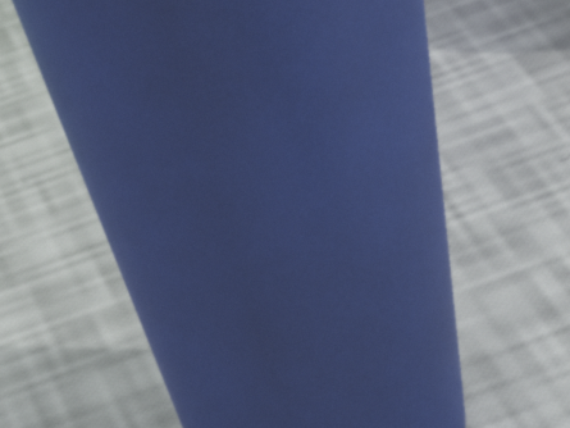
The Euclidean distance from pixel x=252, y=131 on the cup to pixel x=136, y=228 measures 3.1 centimeters.
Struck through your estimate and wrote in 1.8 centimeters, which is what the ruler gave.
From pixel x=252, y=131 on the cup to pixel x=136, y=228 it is 1.8 centimeters.
